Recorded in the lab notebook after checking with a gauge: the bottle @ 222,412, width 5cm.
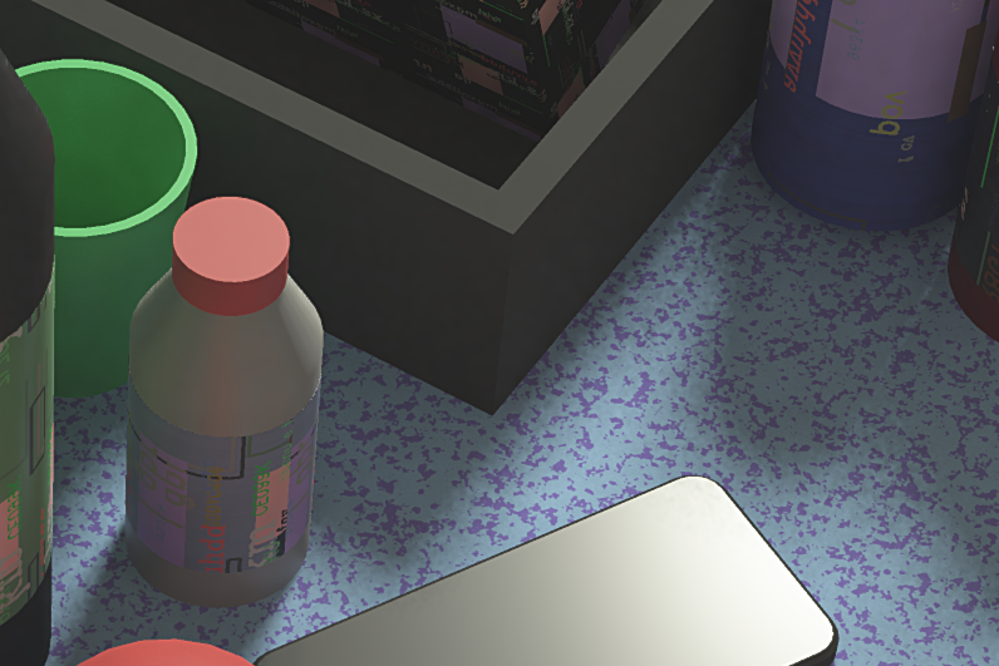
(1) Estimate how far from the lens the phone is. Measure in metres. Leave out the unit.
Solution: 1.28
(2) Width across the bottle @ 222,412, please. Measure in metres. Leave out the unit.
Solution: 0.05
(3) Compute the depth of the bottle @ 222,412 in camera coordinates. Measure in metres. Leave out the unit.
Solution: 1.24
